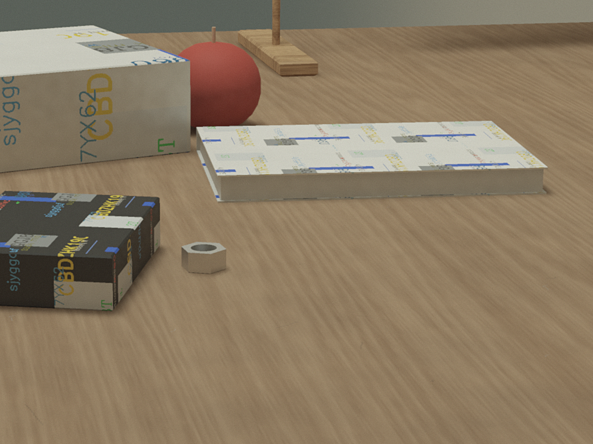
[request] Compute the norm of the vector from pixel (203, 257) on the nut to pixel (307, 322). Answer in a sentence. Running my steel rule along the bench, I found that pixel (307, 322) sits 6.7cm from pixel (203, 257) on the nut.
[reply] Taking depth into account, pixel (203, 257) on the nut and pixel (307, 322) are 6.7cm apart.
